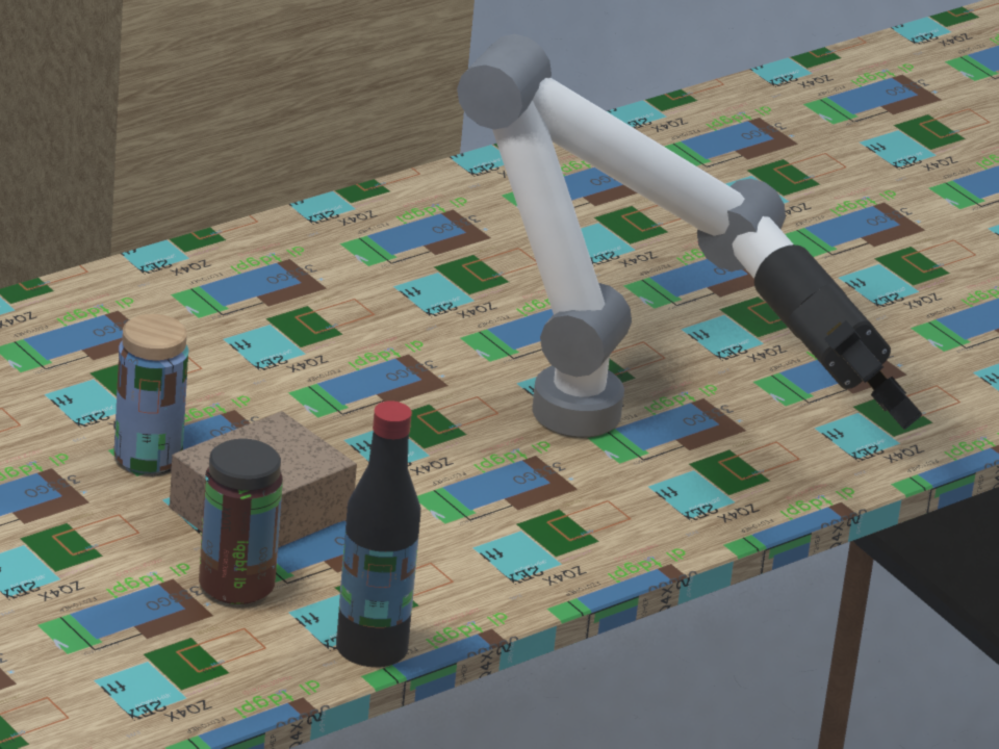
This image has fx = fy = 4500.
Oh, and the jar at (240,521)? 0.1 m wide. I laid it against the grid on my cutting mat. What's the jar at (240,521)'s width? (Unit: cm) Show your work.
Real size ≈ 10.0 cm (from the question)
There's nothing to calculate: the width is 10.0 cm.
